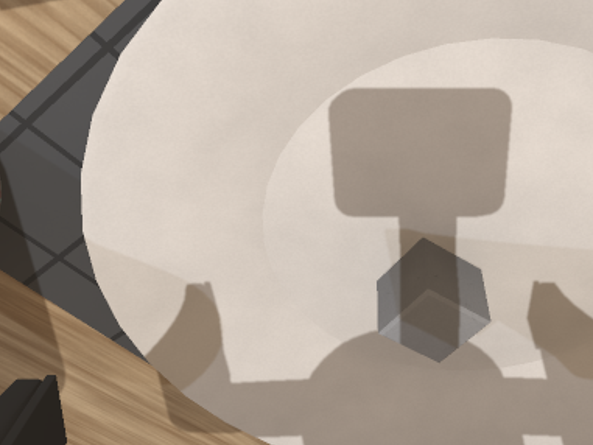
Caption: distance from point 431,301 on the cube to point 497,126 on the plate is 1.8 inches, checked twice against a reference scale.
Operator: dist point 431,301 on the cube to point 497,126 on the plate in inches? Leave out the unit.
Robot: 1.8
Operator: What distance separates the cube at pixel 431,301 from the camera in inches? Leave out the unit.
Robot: 6.8
